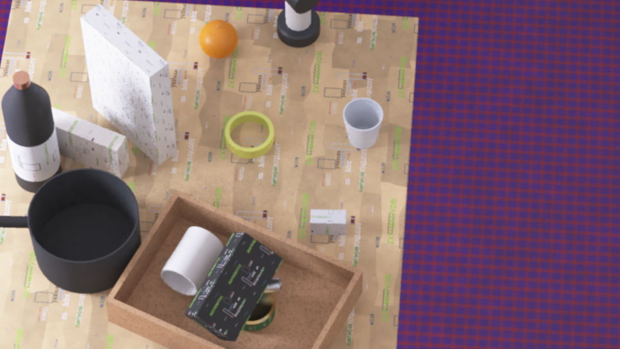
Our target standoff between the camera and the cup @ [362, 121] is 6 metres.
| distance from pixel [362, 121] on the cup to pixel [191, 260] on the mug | 0.47 metres |
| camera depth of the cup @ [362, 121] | 4.55 metres |
